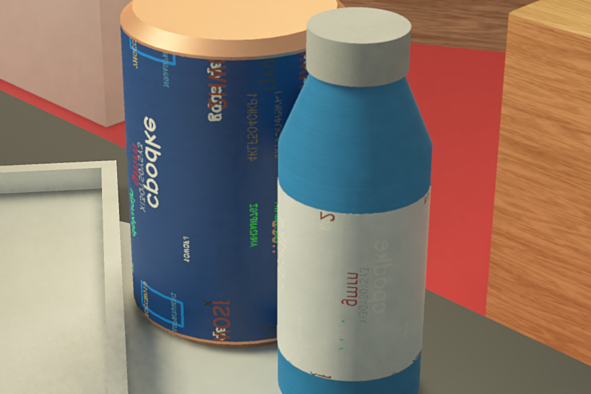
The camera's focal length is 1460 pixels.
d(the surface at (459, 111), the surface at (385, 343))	2.42 metres
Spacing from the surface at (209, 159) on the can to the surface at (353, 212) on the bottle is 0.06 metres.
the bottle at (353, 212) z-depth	0.44 metres
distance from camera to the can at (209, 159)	0.47 metres
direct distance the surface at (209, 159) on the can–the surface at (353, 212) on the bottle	0.06 metres
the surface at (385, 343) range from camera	0.46 metres
